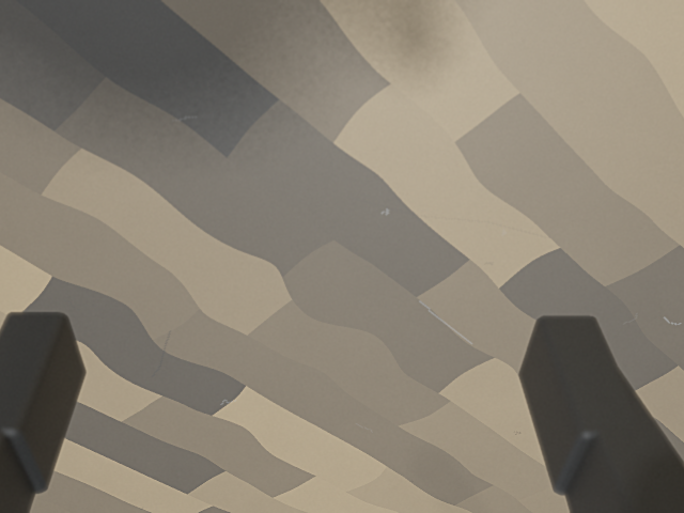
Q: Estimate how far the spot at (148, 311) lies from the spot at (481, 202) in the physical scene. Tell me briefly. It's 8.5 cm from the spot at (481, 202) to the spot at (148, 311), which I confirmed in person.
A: 8.5 cm
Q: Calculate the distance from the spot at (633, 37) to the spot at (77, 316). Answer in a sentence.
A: I get 13.8 cm.
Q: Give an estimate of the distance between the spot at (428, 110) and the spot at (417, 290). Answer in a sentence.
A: It comes to 4.9 cm.
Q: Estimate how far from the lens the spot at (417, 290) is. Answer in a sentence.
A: It's 16.3 cm away.
